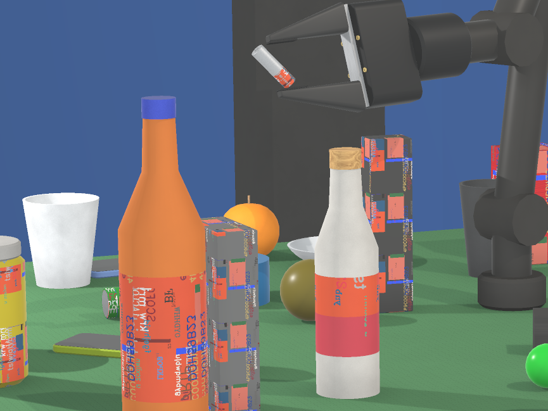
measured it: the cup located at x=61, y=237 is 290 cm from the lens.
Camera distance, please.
290 cm

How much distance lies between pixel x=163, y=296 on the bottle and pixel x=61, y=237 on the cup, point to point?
75 cm

